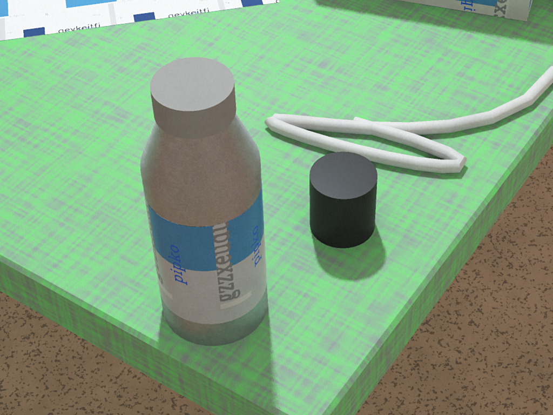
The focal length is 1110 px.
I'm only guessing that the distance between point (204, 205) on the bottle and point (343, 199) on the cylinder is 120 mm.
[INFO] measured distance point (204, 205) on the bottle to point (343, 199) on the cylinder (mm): 93
